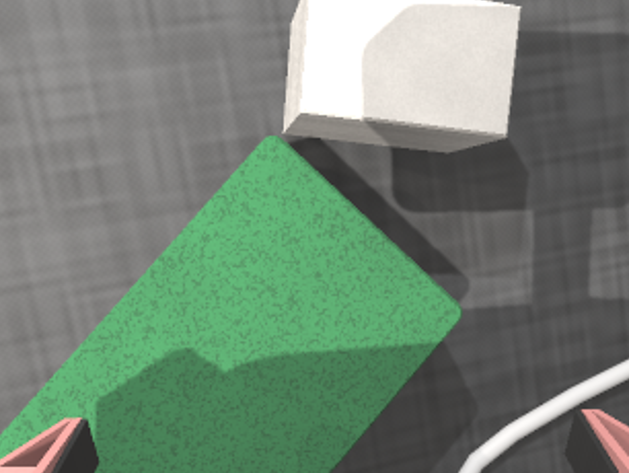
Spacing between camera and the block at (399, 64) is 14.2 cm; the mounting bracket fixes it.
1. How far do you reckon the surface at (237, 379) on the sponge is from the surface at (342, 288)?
3.7 cm
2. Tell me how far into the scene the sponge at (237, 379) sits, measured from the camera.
14.3 cm
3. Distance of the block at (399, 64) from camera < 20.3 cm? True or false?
true
